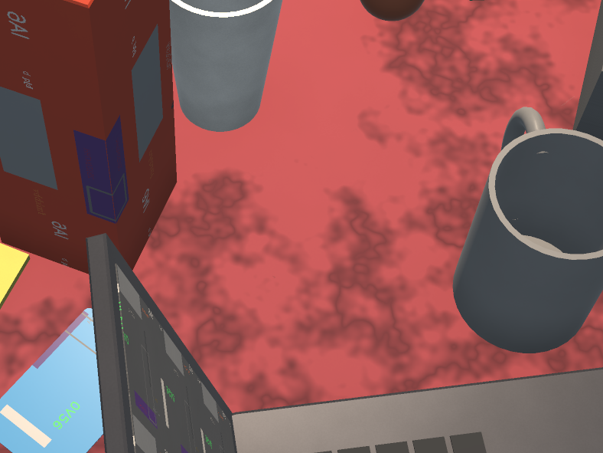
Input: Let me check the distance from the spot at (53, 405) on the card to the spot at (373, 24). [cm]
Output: 31.2 cm
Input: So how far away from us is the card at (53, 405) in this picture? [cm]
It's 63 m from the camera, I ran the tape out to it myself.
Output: That 63 m doesn't fit this picture. I'd estimate 62.9 cm.
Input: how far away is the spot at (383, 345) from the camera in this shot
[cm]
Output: 66 cm
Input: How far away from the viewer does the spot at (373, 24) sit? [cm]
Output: 77.3 cm
